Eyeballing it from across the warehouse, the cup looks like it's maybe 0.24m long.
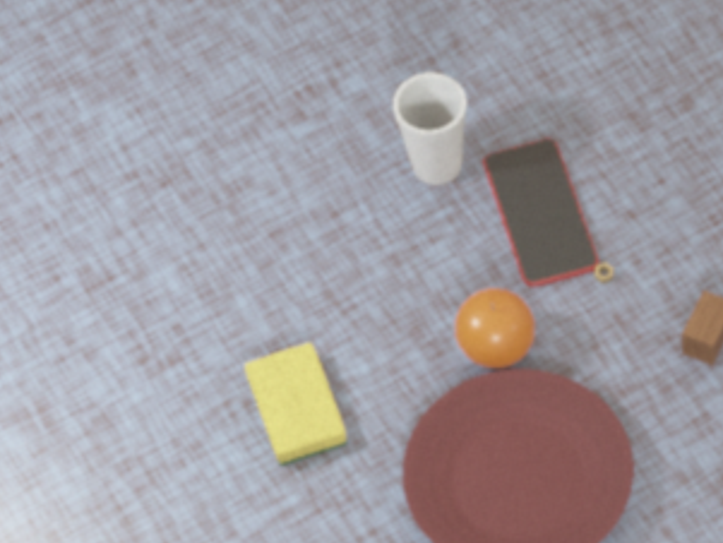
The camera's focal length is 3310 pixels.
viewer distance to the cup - 3.11m
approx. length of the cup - 0.1m
